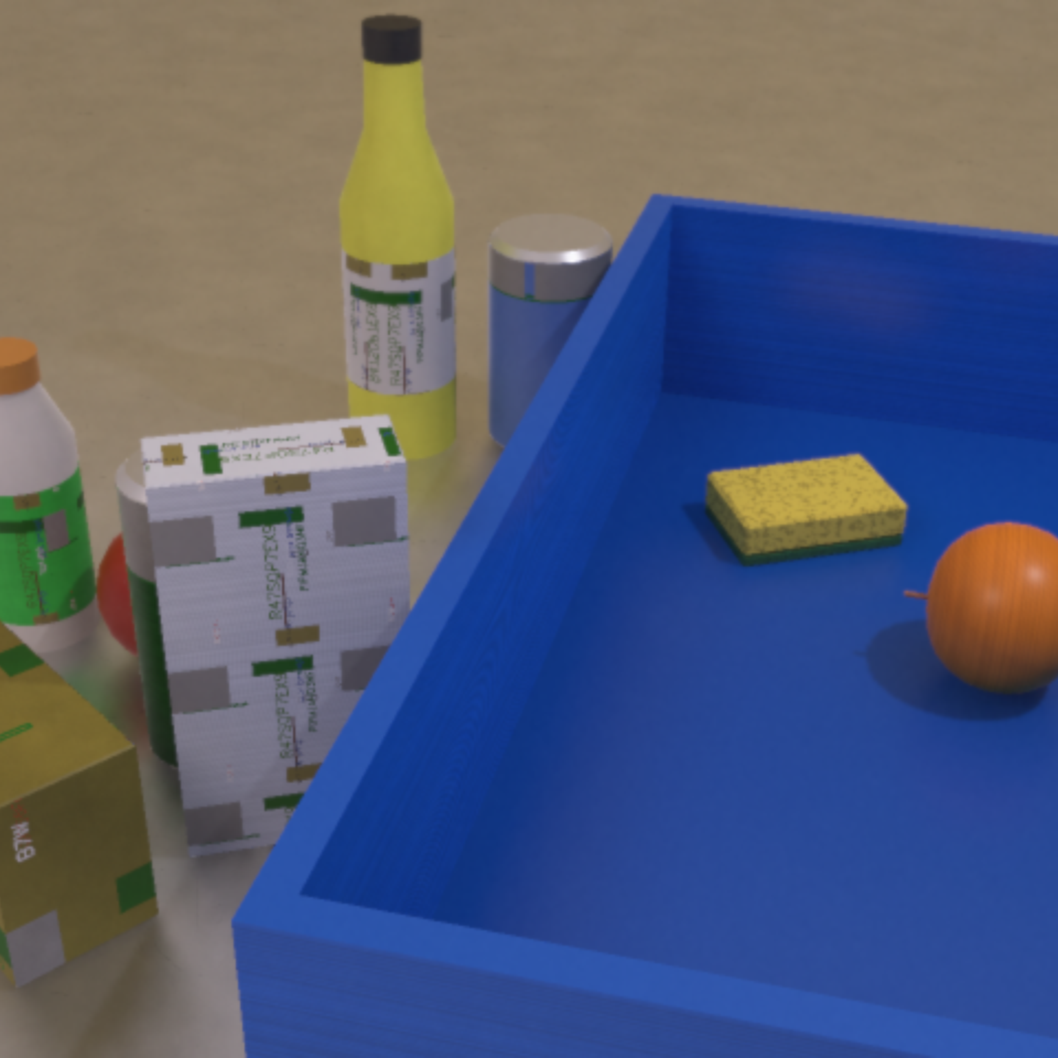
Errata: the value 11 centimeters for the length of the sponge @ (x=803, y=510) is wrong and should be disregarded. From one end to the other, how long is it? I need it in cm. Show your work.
Depth ≈ 85.7 cm
Opposite edges: (711, 521), (899, 498)
Size in the image = √((899 − 711)² + (521 − 498)²) = 189 px
Focal length ≈ 1690 px
Real size = depth × size in the image ÷ focal length = 85.7 × 189 ÷ 1690 = 9.6 cm
